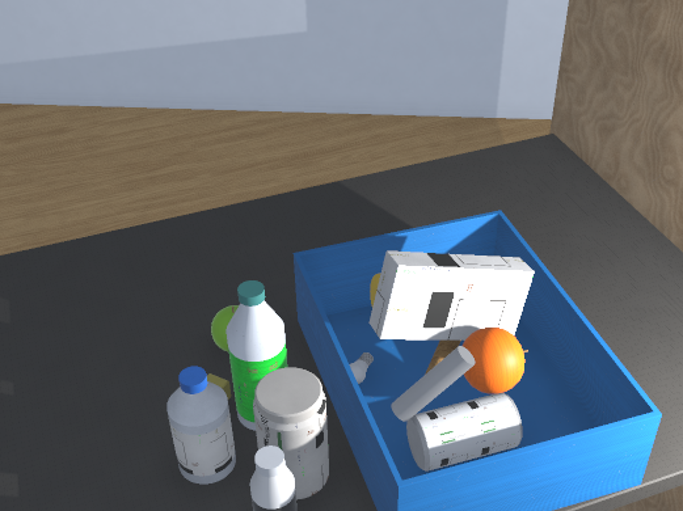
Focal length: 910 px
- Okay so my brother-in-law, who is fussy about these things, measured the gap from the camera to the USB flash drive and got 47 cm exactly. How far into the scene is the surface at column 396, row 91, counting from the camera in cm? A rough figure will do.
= 344
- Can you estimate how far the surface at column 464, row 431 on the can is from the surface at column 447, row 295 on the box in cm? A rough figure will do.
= 16
